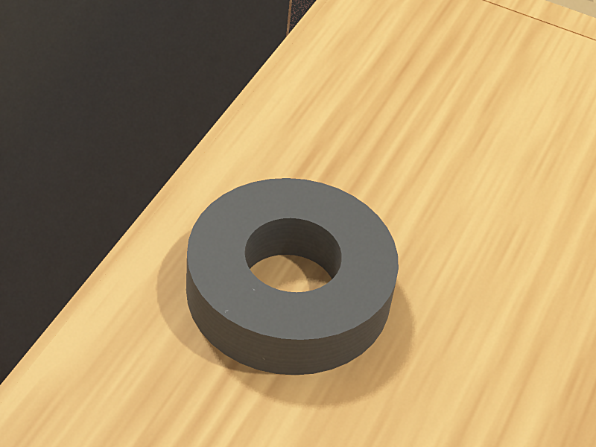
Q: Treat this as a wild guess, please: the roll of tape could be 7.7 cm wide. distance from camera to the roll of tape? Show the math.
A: Actual size ~ 6.7 cm
Endpoints: (187, 256), (392, 296)
Size in pixels = sqrt((392 - 187)**2 + (296 - 256)**2) = 209 px
Focal length ~ 1210 px
Depth = focal length * actual size / size in pixels = 1210 * 6.7 / 209 = 38.8 cm
